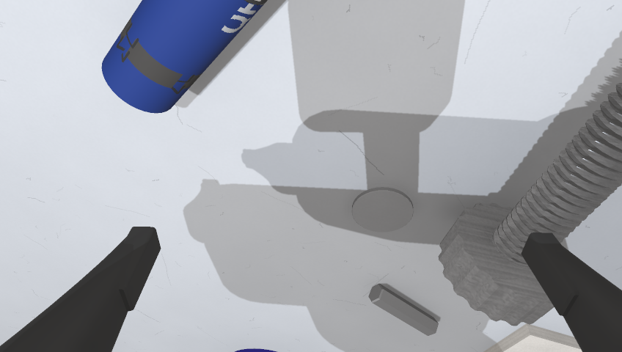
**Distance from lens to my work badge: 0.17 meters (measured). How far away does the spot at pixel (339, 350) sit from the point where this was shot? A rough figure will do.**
0.23 meters

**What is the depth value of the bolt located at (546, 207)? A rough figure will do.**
0.11 meters

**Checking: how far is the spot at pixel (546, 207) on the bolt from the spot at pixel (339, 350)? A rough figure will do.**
0.16 meters

